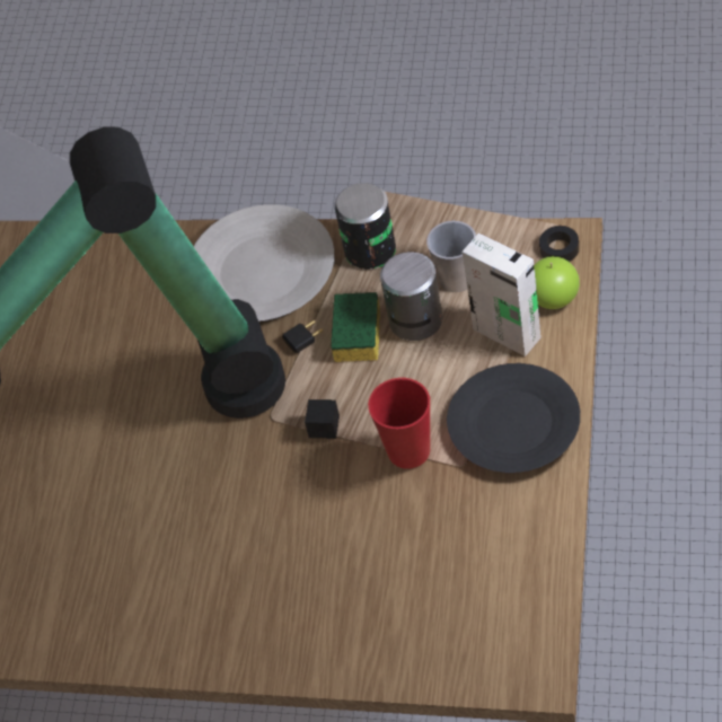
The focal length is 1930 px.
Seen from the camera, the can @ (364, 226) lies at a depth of 8.7 feet.
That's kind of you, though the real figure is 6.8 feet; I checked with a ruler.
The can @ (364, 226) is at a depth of 6.8 feet.
